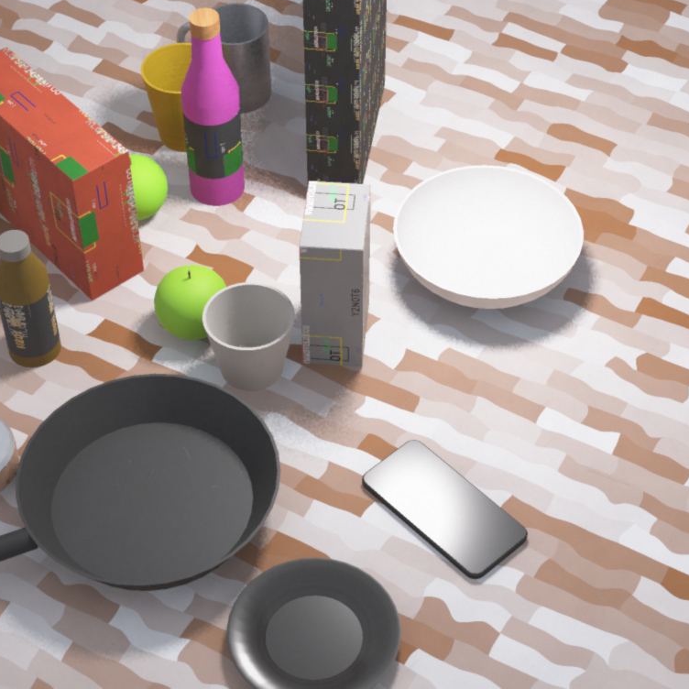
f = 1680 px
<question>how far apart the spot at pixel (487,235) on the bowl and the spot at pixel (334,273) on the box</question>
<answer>about 0.9 feet</answer>
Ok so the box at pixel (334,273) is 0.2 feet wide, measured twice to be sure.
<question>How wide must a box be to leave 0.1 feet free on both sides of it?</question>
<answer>0.4 feet</answer>
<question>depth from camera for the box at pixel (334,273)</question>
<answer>about 4.8 feet</answer>
